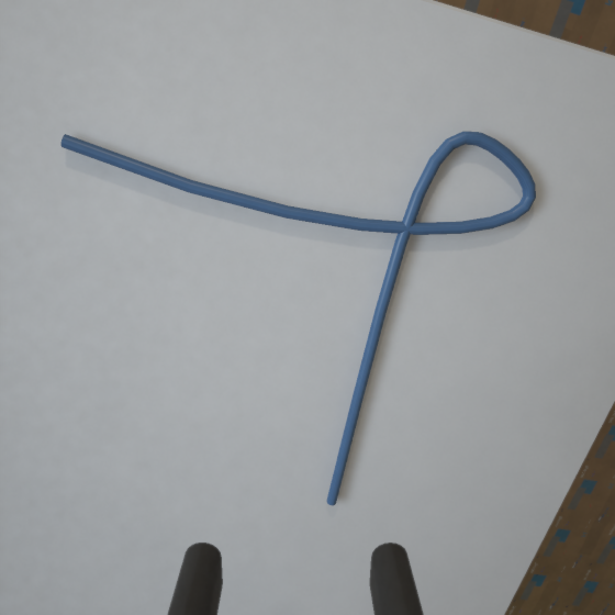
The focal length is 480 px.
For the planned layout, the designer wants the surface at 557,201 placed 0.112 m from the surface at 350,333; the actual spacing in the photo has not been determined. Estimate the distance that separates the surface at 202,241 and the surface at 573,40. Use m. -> approx. 1.015 m
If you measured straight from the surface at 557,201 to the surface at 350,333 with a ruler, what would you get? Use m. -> approx. 0.138 m
